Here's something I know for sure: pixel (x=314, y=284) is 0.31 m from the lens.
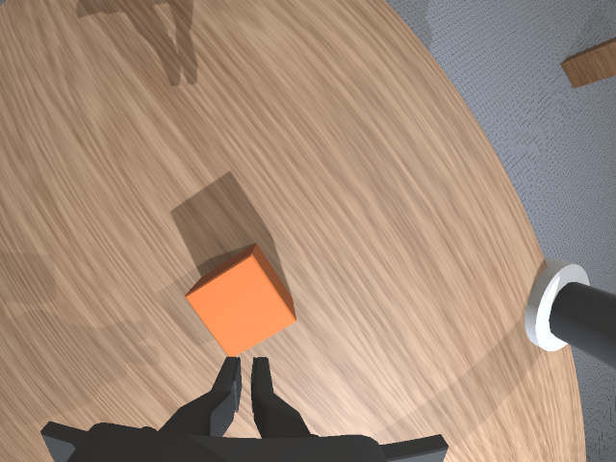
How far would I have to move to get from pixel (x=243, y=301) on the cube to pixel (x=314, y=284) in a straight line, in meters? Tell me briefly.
Pixel (x=243, y=301) on the cube and pixel (x=314, y=284) are 0.089 m apart.
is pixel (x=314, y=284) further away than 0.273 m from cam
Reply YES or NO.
YES
